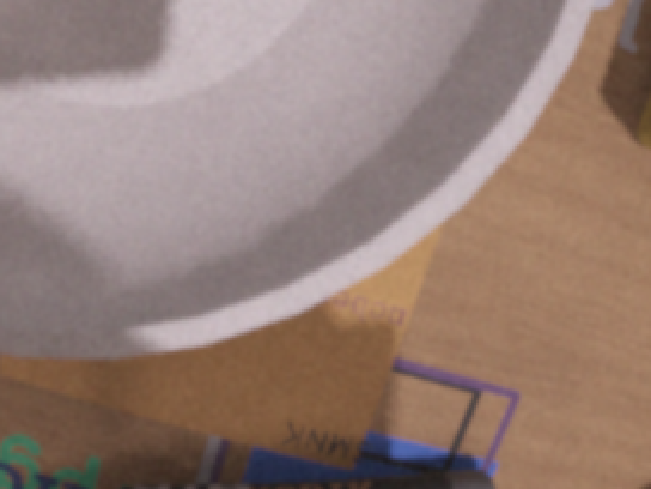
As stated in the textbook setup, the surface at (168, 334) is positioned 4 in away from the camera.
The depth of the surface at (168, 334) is 4 in.
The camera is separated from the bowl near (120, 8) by 6 in.
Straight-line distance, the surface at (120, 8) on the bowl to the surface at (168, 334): 3 in.
